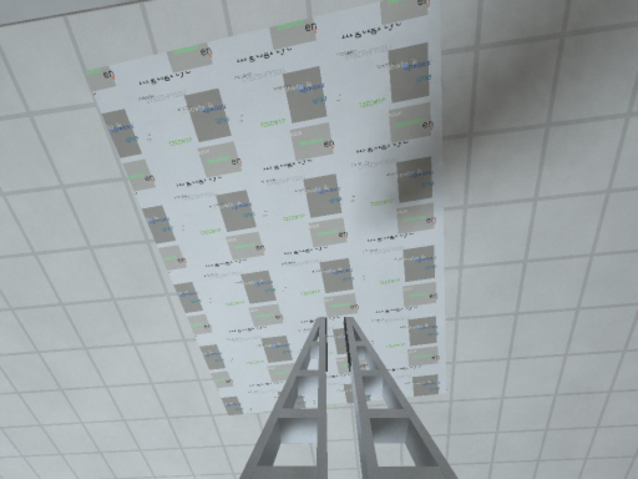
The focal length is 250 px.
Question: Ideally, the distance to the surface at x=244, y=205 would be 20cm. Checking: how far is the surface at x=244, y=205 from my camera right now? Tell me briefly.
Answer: The z-distance from the camera to the surface at x=244, y=205 is 17.9cm.

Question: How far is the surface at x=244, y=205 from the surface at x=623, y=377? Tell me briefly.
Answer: The vector from the surface at x=244, y=205 to the surface at x=623, y=377 has a length of 35.1cm.

